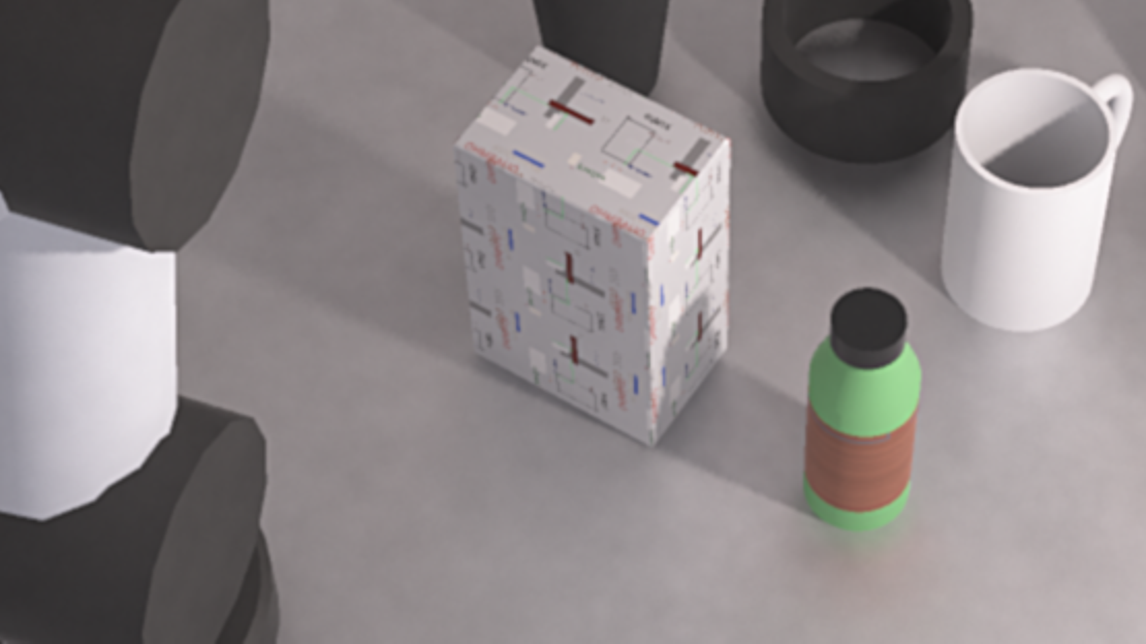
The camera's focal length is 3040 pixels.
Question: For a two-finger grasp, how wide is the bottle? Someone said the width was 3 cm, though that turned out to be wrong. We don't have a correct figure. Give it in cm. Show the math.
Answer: Distance from the camera: about 119.2 cm
Edges: (808, 405), (916, 412)
Span in the image = sqrt((916 - 808)^2 + (412 - 405)^2) = 108 px
True span = distance from the camera * span in the image / focal length = 119.2 * 108 / 3040 = 4.2 cm
